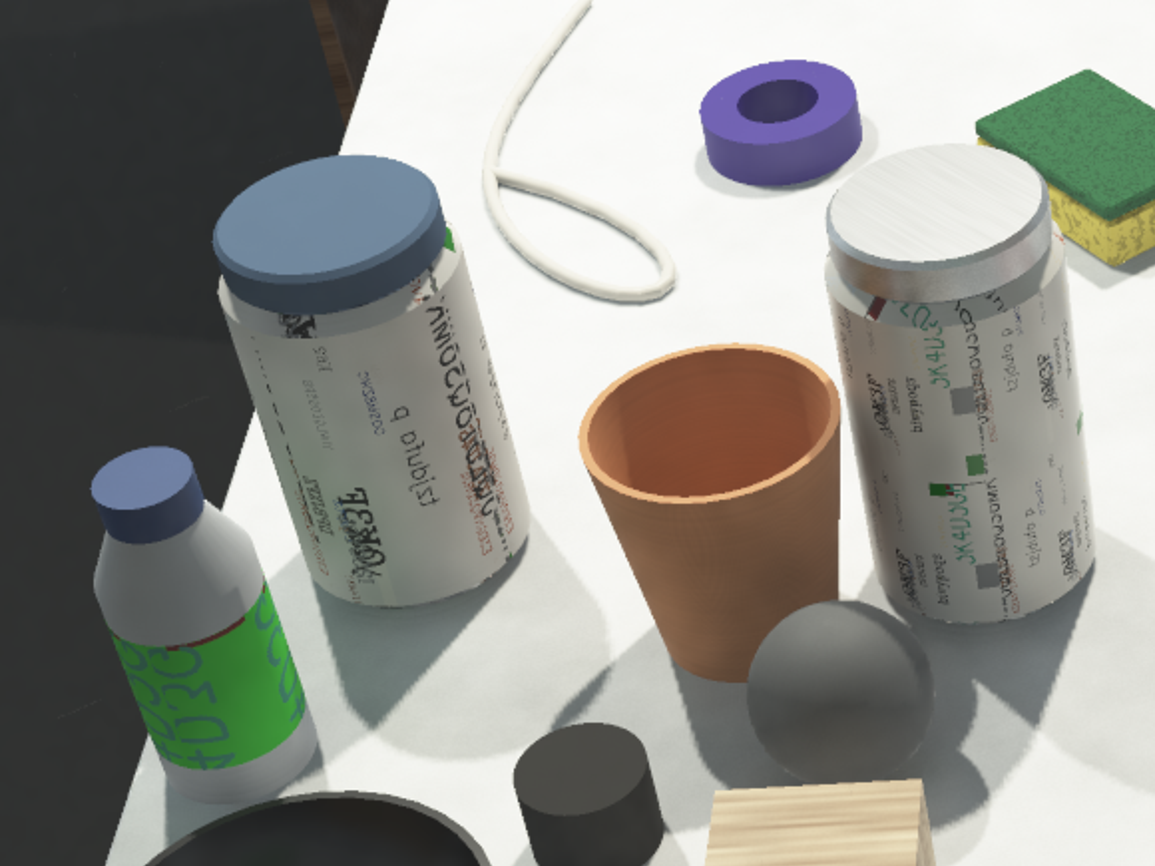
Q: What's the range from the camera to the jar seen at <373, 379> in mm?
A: 982
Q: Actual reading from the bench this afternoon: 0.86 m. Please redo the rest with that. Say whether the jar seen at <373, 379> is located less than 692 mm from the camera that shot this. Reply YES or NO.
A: NO
